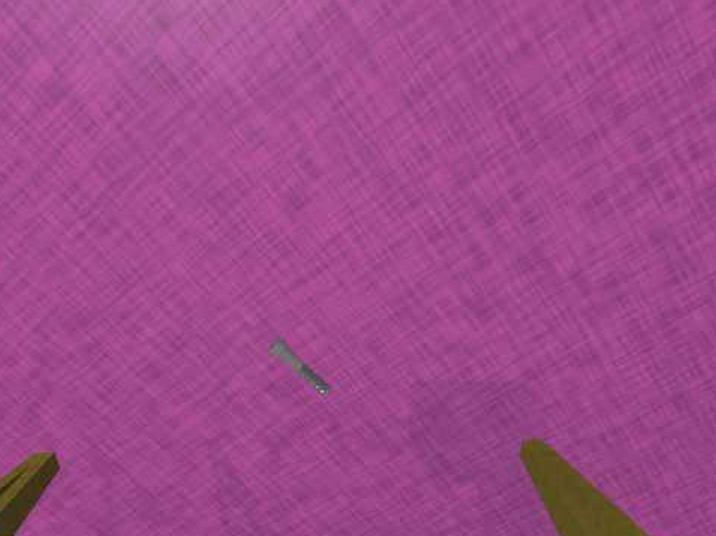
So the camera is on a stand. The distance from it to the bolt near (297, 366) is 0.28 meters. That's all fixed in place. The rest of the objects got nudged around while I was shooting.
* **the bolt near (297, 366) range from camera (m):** 0.28
